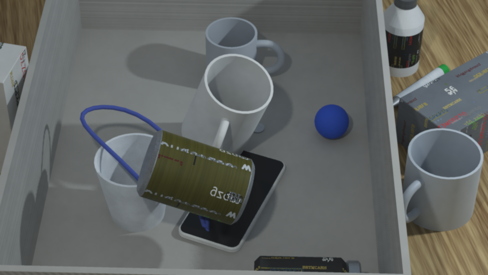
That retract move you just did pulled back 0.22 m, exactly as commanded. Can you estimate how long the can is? It comes to about 0.12 m.
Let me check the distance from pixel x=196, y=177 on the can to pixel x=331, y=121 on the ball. That's roughly 0.28 m.
